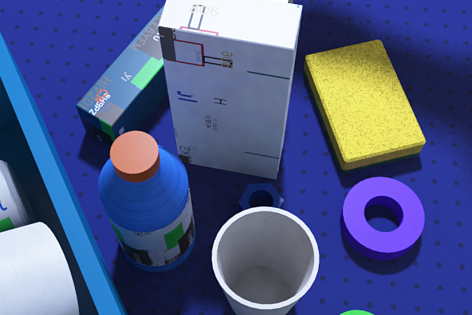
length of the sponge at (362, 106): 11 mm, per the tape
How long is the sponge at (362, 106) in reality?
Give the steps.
11 mm can't be right, so I'll go by the picture.
Depth ≈ 59.1 cm
Endpoints: (342, 47), (385, 163)
Apparent size = √((385 − 342)² + (163 − 47)²) = 124 px
Focal length ≈ 670 px
Real size = depth × apparent size ÷ focal length = 59.1 × 124 ÷ 670 = 10.9 cm
